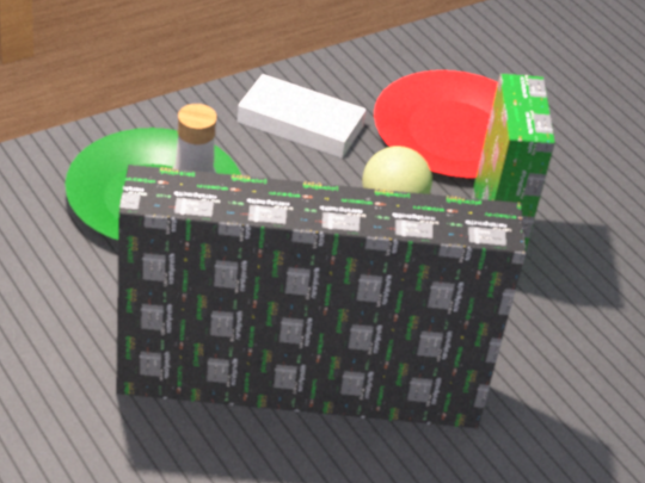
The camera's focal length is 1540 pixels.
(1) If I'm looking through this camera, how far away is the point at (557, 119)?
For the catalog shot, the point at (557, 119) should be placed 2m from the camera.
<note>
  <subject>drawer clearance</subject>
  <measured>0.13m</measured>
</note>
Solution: 1.63m
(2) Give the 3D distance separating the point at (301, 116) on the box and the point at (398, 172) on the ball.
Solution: 0.15m
